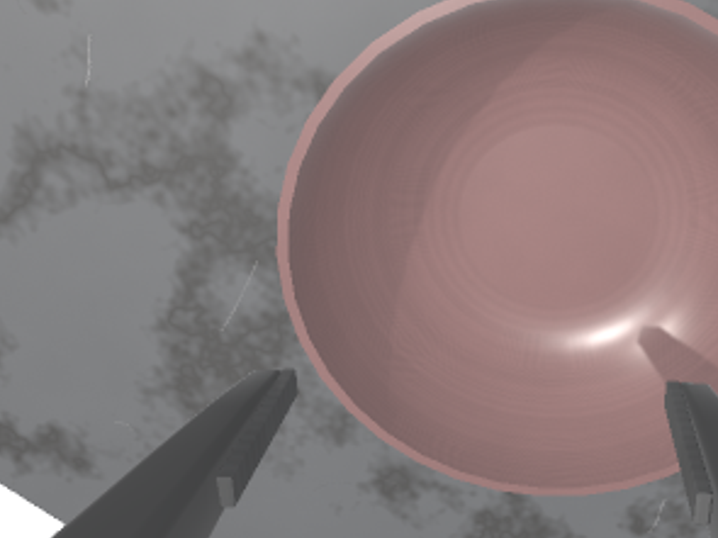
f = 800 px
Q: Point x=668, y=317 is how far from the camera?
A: Roughly 23.9 cm.
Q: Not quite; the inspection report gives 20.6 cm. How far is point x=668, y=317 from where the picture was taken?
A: That's 20.6 cm.
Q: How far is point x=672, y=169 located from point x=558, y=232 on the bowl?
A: I get 3.4 cm.
